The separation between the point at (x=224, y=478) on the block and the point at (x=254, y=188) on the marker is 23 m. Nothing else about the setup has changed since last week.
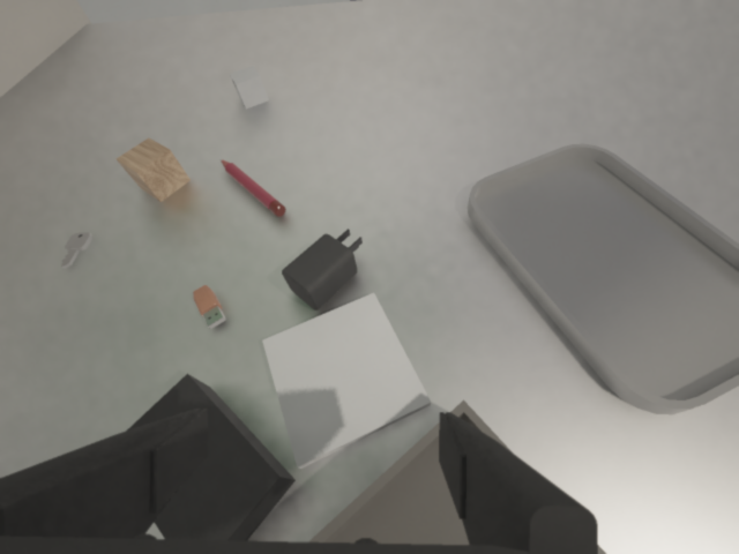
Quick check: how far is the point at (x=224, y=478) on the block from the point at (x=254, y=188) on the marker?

That 23 m doesn't fit this picture. I'd estimate 23 cm.

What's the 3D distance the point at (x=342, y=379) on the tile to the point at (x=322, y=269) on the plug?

7 cm.

